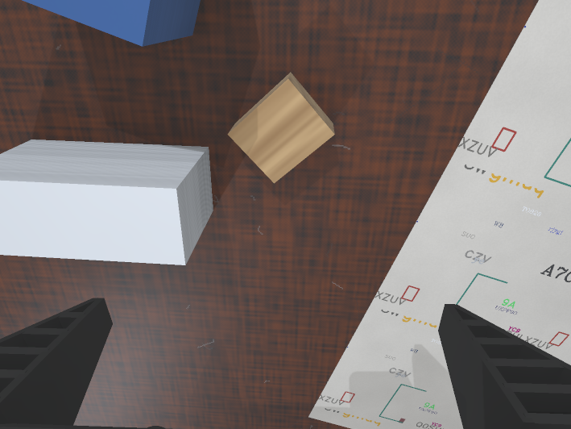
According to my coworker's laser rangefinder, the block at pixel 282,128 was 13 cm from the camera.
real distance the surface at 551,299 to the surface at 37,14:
23 cm
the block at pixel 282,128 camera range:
13 cm
